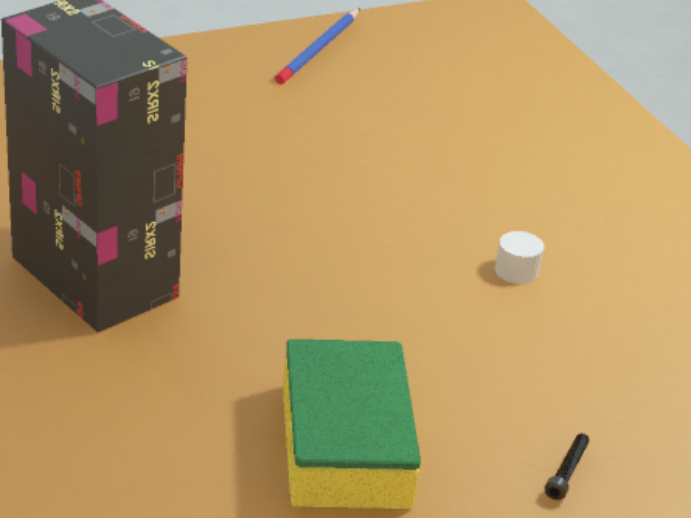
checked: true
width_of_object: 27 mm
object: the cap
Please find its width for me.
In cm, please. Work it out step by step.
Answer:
Physical size = 2.7 cm (your figure)
There's nothing to calculate: the width is 2.7 cm.
